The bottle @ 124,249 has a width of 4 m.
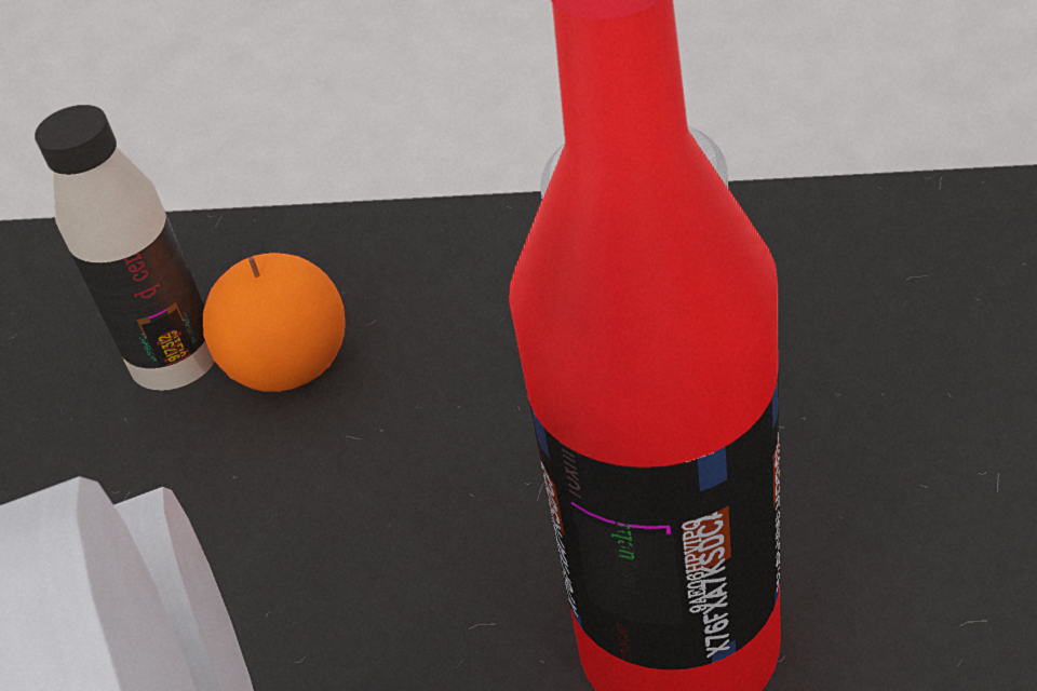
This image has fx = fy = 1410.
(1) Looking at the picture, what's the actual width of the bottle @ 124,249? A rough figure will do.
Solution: About 4 centimetres, going by the photo. Is 4 m a typo?
